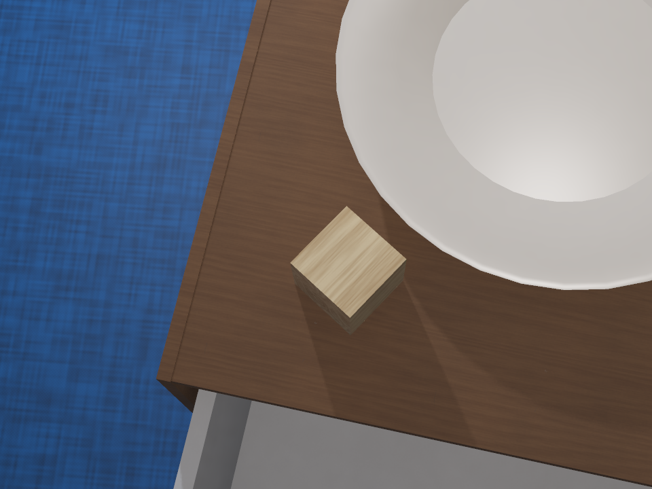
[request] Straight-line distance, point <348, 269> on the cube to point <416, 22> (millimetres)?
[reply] The distance is about 122 millimetres.
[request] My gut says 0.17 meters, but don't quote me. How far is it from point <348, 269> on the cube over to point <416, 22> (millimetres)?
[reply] Roughly 122 millimetres in a straight line.
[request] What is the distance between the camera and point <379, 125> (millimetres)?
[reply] Maybe 438 millimetres.
